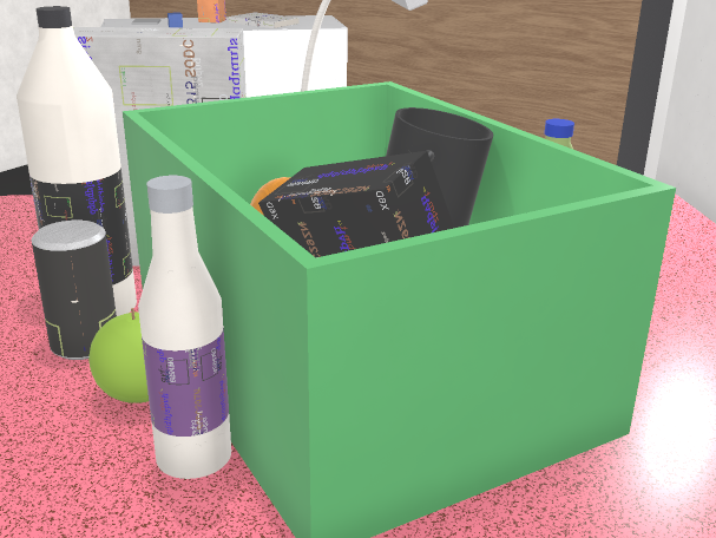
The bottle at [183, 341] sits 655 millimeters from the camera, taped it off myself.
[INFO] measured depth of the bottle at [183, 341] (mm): 655
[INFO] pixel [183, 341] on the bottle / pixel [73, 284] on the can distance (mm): 252
